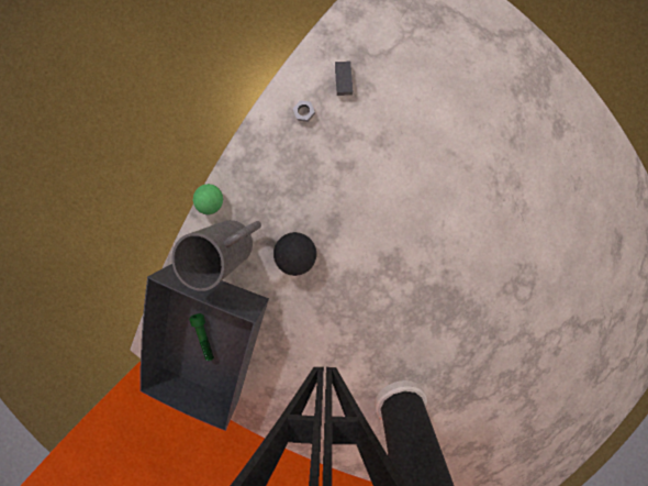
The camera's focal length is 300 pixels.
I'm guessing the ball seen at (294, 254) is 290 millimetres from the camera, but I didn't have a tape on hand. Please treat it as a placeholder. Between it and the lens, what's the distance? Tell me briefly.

Depth: 357 millimetres.

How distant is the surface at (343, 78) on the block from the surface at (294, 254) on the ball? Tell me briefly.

Estimated: 240 millimetres.

